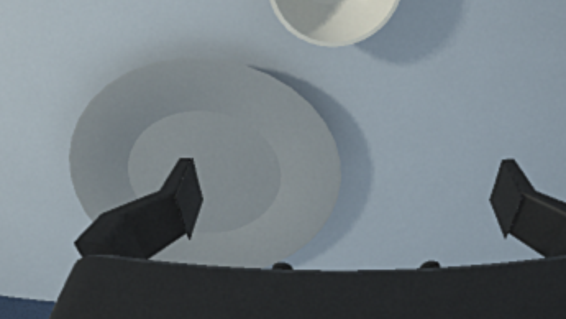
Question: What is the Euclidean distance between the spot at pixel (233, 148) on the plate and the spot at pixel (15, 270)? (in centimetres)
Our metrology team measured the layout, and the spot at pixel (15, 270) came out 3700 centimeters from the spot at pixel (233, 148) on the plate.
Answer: 3700 centimeters can't be right. It looks like about 33.1 centimeters.

